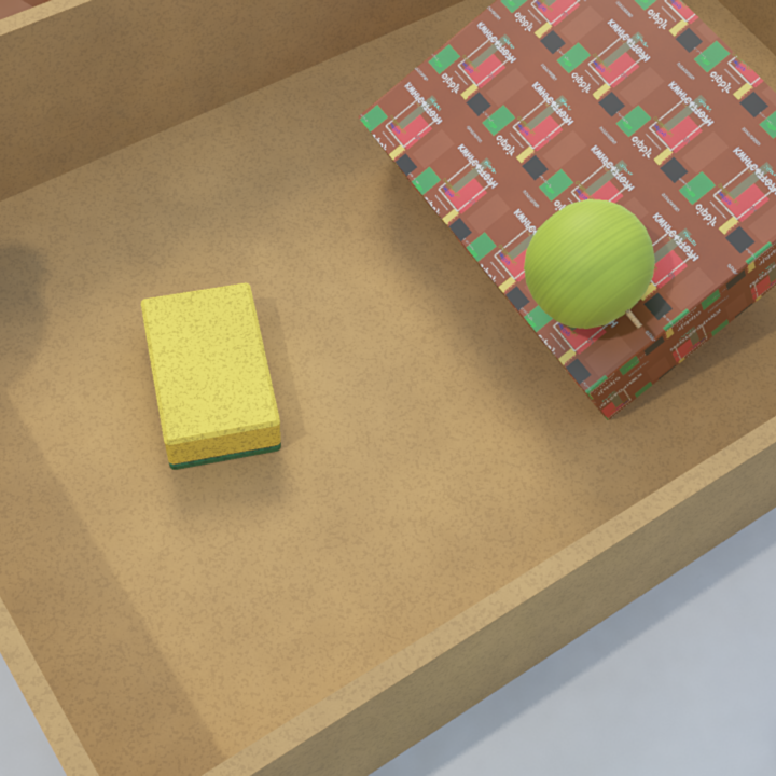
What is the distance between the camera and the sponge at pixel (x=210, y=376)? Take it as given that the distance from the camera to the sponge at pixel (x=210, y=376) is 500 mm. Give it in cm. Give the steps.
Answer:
Distance ≈ 50.0 cm (as stated)
Answer: 50.0 cm
